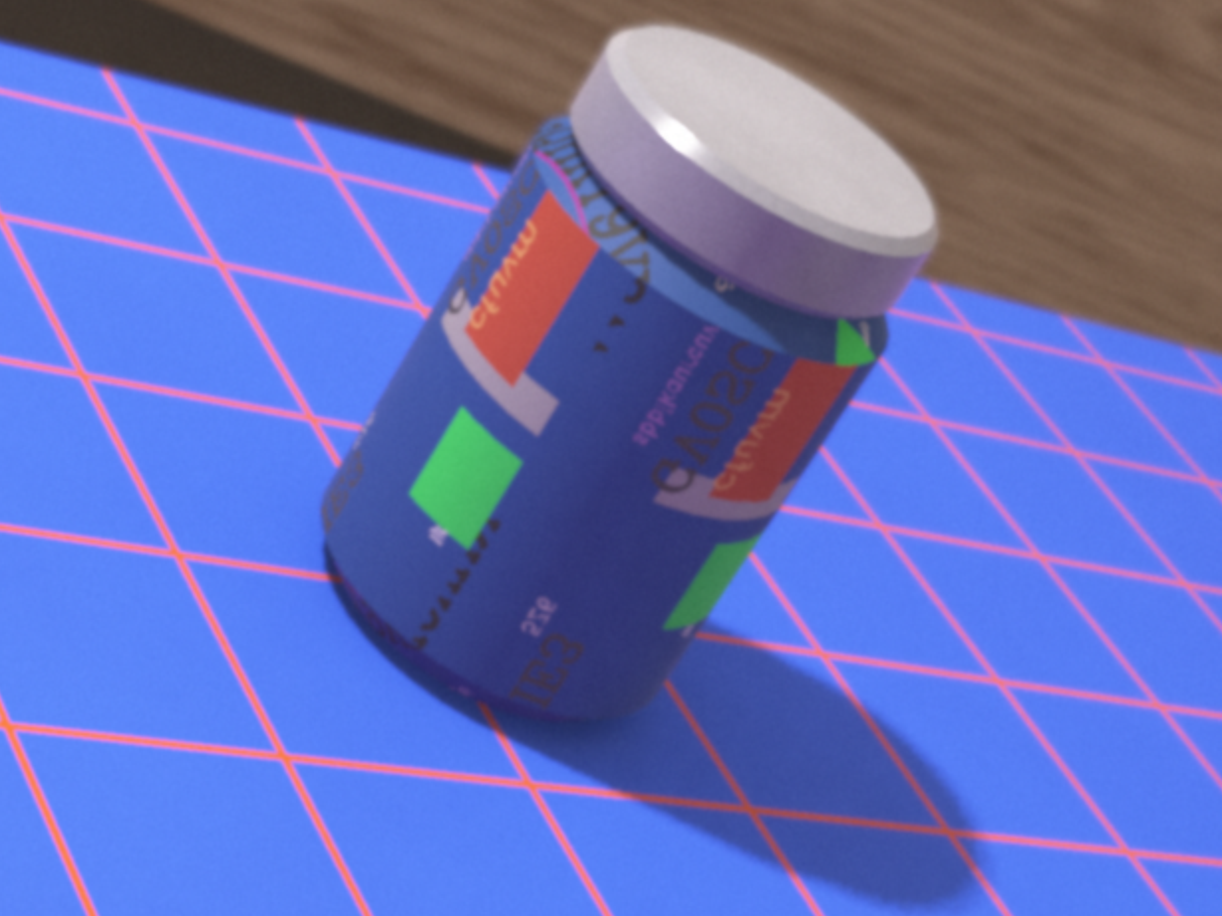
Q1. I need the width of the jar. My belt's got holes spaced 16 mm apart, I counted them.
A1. About 60 mm

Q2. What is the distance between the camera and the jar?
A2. About 478 mm

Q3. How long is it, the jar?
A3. About 106 mm

